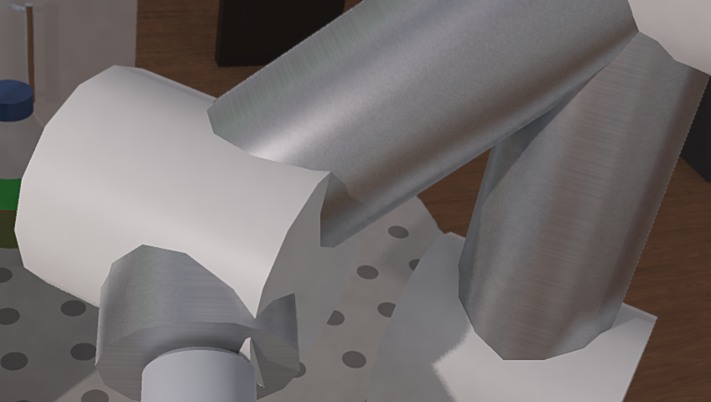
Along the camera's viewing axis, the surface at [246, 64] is 105.7 inches out.
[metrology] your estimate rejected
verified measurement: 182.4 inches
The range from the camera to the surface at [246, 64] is 182.4 inches.
